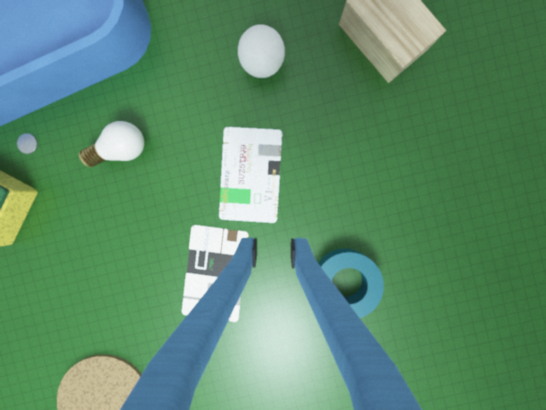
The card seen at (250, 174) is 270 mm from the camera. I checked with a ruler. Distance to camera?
270 mm
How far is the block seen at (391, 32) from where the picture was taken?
231 mm
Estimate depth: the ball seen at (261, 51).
229 mm
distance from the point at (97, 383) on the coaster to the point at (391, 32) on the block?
413 mm
